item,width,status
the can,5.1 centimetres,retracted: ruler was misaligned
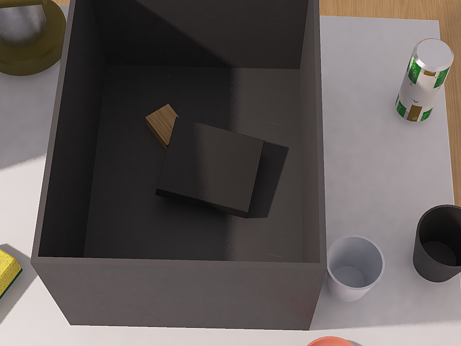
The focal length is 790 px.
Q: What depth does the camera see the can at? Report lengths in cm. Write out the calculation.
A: Actual size ≈ 5.1 cm
Opposite edges: (405, 73), (442, 87)
Size in the image = √((442 - 405)² + (87 - 73)²) = 40 px
Distance from the camera = focal length × actual size / size in the image = 790 × 5.1 / 40 = 100.7 cm
